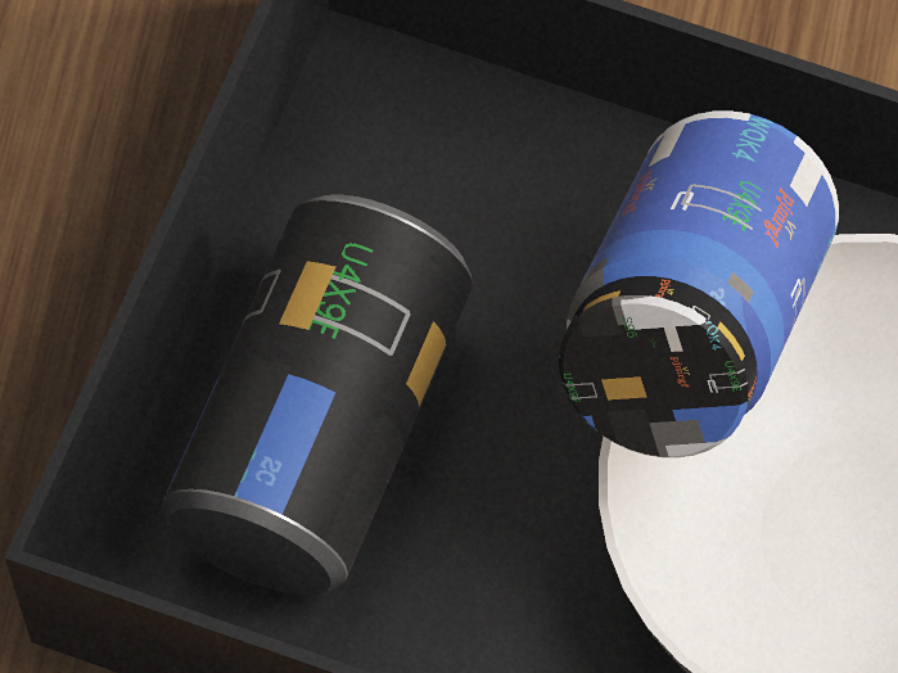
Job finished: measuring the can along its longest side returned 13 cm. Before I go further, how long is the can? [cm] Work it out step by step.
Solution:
Actual size = 13.0 cm (your figure)
There's nothing to calculate: the length is 13.0 cm.
